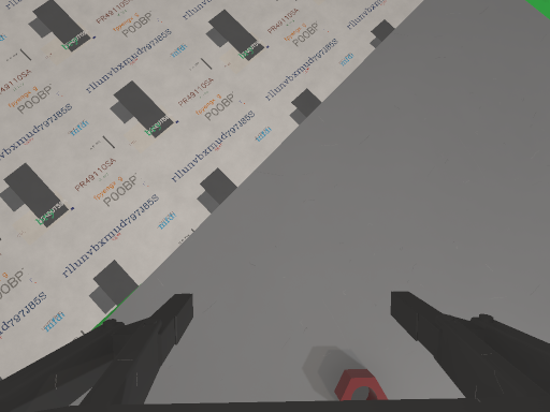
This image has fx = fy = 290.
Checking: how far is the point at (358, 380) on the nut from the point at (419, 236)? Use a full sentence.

The segment joining the point at (358, 380) on the nut and the point at (419, 236) has a length of 13 cm.

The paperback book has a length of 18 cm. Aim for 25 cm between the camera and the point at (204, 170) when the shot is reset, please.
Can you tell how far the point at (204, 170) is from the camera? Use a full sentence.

The range from the camera to the point at (204, 170) is 88.3 cm.

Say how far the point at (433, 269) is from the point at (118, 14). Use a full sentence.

The direct distance between the point at (433, 269) and the point at (118, 14) works out to 118 cm.

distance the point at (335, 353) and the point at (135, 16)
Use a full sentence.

The vector from the point at (335, 353) to the point at (135, 16) has a length of 115.7 cm.

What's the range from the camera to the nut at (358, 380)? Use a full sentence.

The distance from the camera to the nut at (358, 380) is 21.8 cm.

